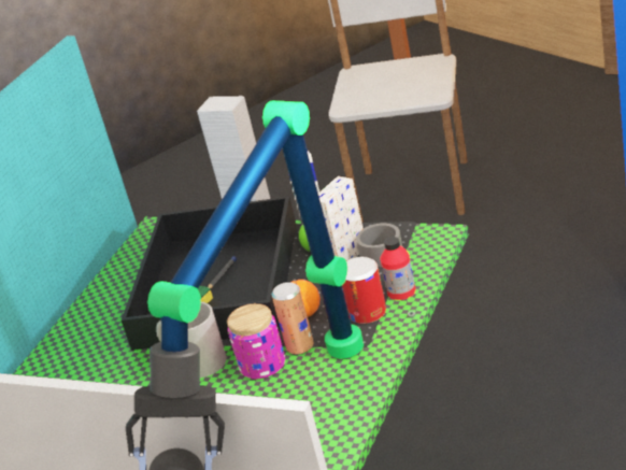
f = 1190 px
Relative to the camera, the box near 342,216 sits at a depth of 2.43 meters.
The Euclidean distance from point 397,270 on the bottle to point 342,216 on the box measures 0.2 meters.
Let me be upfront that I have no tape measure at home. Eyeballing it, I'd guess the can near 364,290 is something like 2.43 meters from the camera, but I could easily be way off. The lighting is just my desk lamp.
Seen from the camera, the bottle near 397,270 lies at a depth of 2.29 meters.
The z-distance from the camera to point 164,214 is 2.66 meters.
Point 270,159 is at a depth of 1.9 meters.
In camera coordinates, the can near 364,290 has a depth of 2.24 meters.
